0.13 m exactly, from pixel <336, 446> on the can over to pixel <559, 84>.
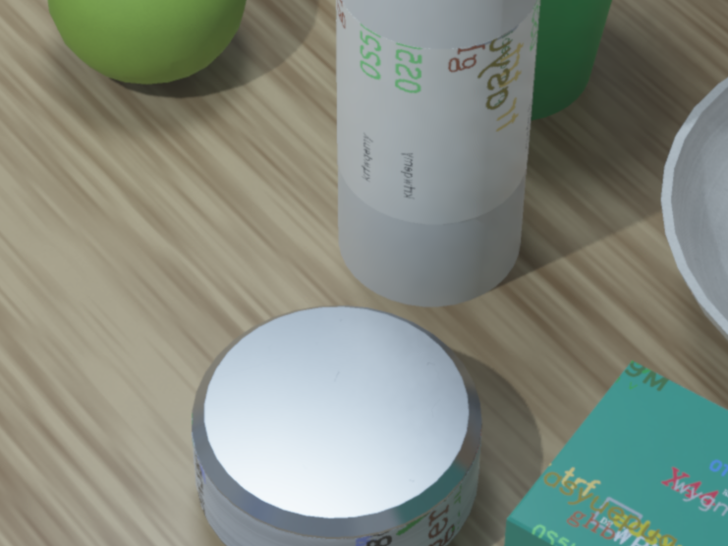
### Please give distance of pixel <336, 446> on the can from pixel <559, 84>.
0.13 m.

